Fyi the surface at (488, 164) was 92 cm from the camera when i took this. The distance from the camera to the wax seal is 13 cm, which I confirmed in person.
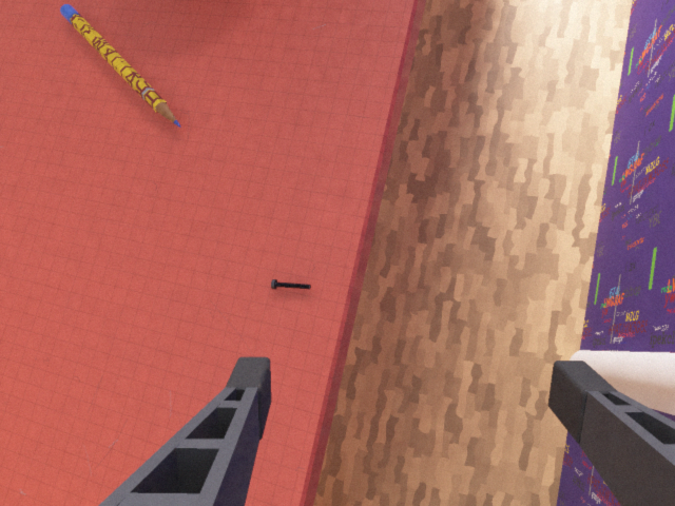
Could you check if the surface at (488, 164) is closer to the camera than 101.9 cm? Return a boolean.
True

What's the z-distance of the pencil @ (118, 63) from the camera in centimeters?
27.2 cm.

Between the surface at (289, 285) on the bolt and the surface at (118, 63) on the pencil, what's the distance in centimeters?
17.1 cm.

